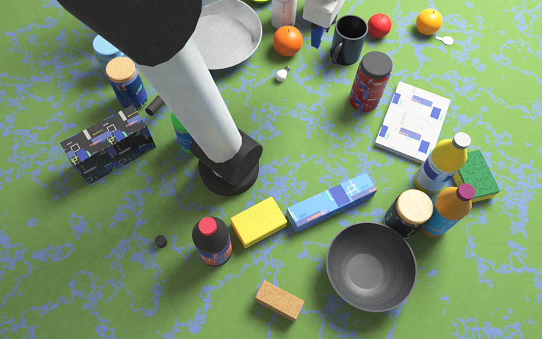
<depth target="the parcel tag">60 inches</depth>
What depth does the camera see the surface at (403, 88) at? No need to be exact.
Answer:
Close to 43 inches.
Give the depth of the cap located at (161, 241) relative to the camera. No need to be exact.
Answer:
36 inches from the camera.
